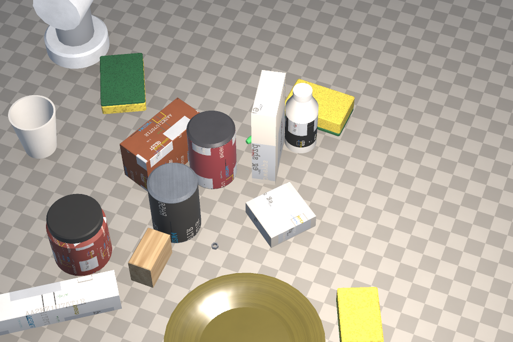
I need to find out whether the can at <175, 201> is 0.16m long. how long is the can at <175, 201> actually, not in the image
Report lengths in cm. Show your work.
Depth ≈ 152.6 cm
Edge pixels: (170, 162), (177, 243)
Size in the image = √((177 - 170)² + (243 - 162)²) = 81 px
Focal length ≈ 1030 px
Real size = depth · size in the image / focal length = 152.6 · 81 / 1030 = 12.0 cm
